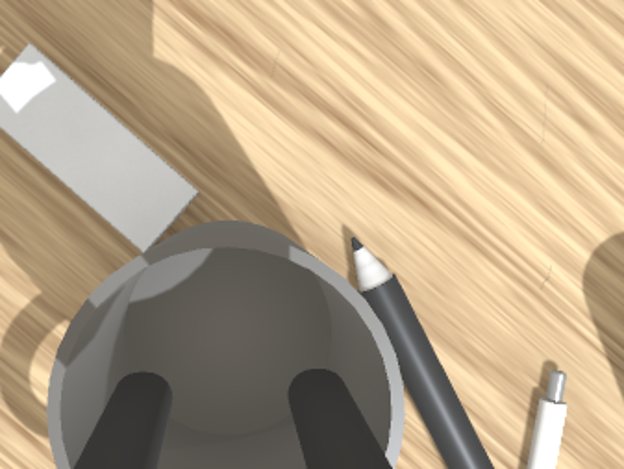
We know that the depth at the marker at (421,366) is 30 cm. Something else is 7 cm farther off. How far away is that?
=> 37 cm
